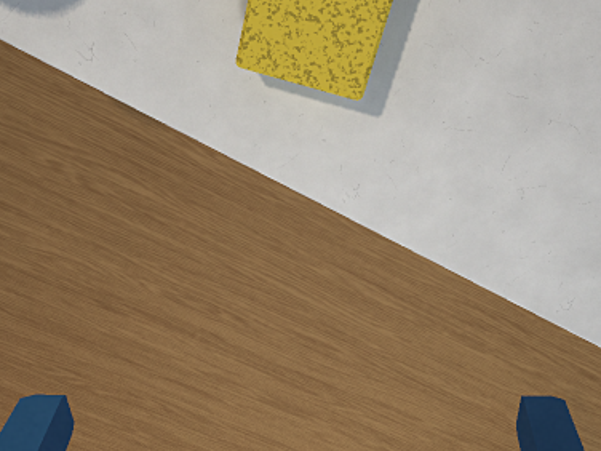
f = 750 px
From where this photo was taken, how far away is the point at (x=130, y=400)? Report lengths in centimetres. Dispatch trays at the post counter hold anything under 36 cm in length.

167.4

